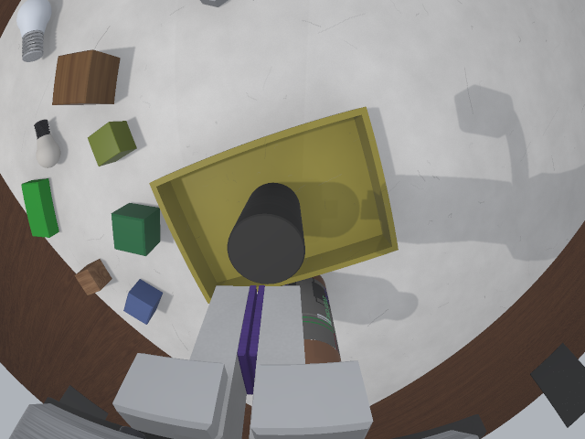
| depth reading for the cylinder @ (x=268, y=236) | 14 cm. |
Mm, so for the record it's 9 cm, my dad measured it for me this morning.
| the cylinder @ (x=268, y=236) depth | 9 cm. |
